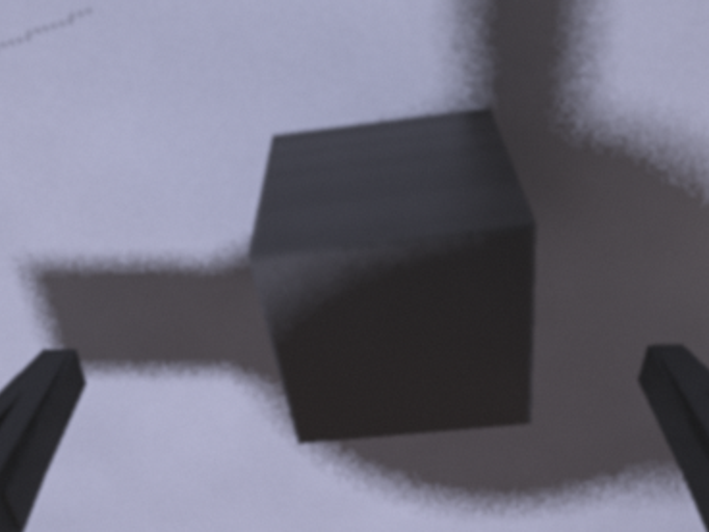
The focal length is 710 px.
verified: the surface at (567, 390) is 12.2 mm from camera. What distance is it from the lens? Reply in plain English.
I think there's been a mix-up: it looks like 12.2 centimetres, not 12.2 mm.

